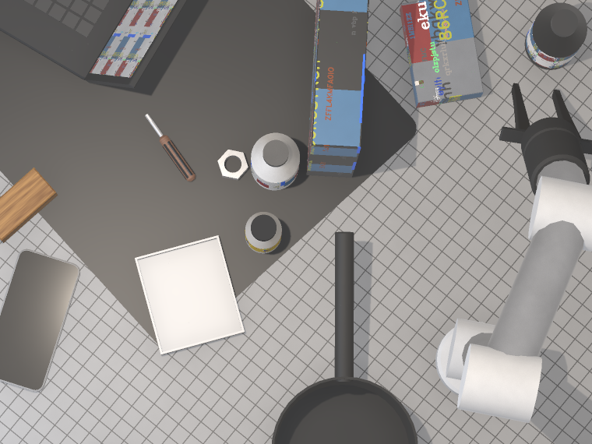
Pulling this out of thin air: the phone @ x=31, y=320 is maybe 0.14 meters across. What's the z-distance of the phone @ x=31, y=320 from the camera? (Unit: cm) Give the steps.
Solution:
Real size ≈ 7.7 cm
Opposite edges: (0, 310), (61, 330)
Size in pixels = √((61 − 0)² + (330 − 310)²) = 64 px
Focal length ≈ 2890 px
Distance from the camera = focal length × real size ÷ size in pixels = 2890 × 7.7 ÷ 64 = 347.7 cm
